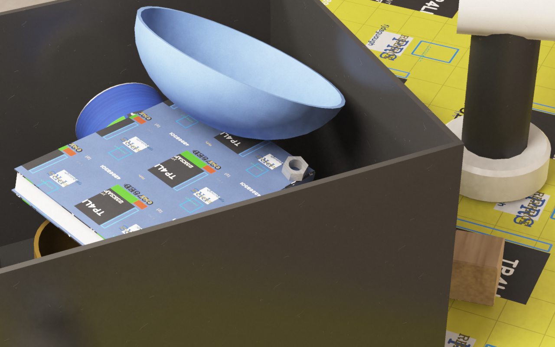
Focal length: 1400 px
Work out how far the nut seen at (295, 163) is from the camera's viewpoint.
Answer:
101.7cm
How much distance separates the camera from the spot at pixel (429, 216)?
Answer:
95.4cm
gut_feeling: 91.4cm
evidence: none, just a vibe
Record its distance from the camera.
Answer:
95.4cm
